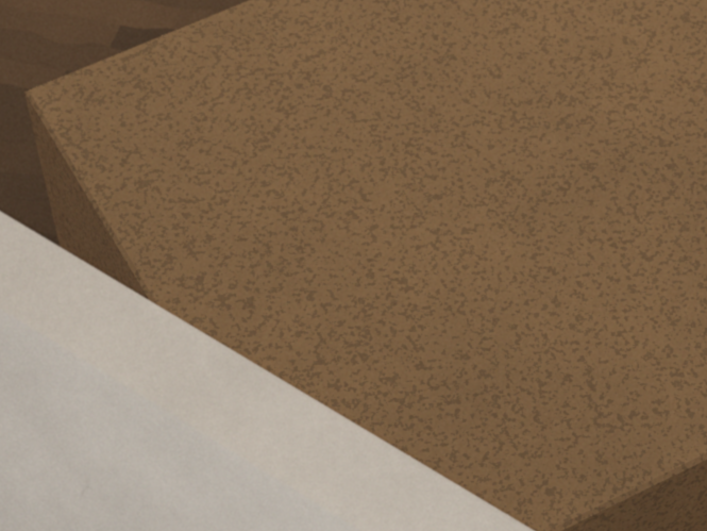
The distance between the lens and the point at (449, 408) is 48.4 cm.
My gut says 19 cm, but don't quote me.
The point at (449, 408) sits 48.4 cm from the camera.
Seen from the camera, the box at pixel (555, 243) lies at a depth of 50.6 cm.
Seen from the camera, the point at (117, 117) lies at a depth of 53.1 cm.
